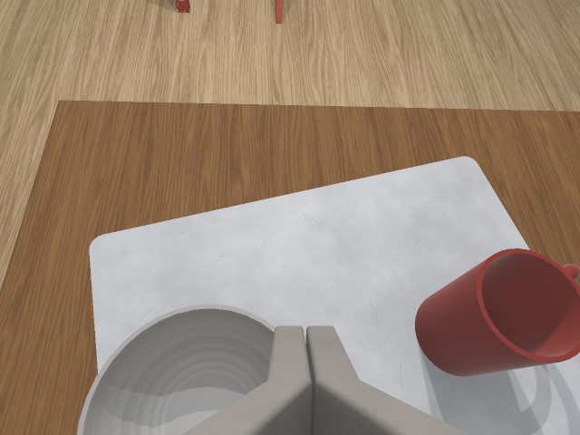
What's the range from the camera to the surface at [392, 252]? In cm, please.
33 cm

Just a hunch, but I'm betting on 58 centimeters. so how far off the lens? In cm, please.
33 cm

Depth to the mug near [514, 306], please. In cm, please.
27.5 cm

